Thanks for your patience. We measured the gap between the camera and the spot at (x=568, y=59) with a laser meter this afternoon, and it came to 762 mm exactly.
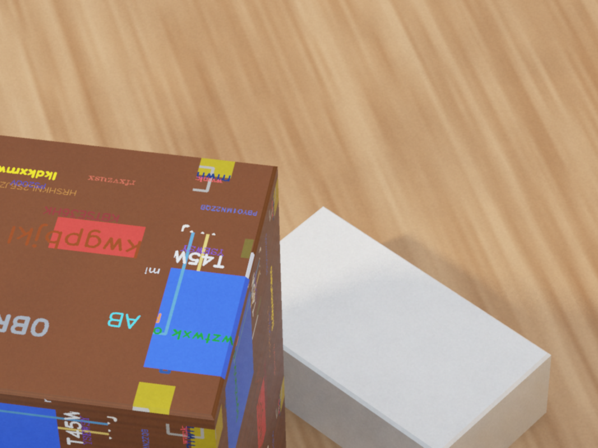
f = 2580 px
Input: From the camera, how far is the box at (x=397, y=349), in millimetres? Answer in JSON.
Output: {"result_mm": 654}
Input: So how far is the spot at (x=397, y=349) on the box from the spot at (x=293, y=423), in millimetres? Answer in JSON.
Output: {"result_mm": 36}
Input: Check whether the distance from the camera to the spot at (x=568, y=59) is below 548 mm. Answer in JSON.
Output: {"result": false}
